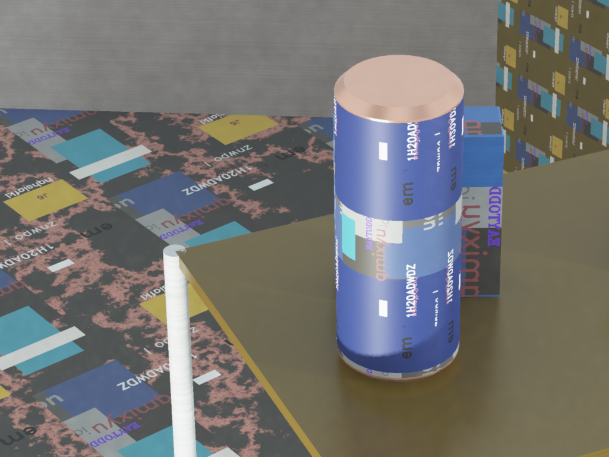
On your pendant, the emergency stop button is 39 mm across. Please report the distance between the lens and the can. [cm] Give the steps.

Physical span: about 14.0 cm
Edge pixels: (398, 54), (398, 381)
Span in pixels = 381 - 54 = 327 px
Focal length: about 2460 px
Depth = focal length * physical span / span in pixels = 2460 * 14.0 / 327 = 105.3 cm
